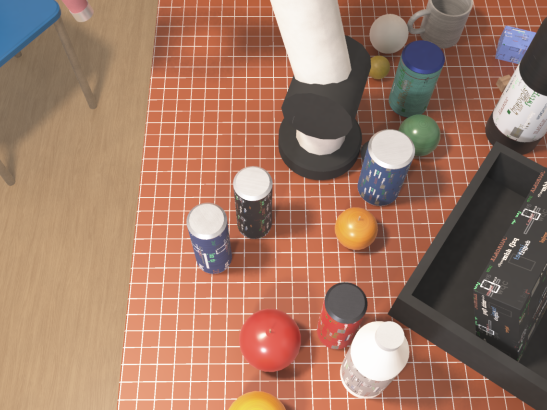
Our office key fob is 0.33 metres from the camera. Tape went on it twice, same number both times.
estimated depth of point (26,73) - 2.21 metres
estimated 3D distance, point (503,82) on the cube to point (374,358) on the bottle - 0.59 metres
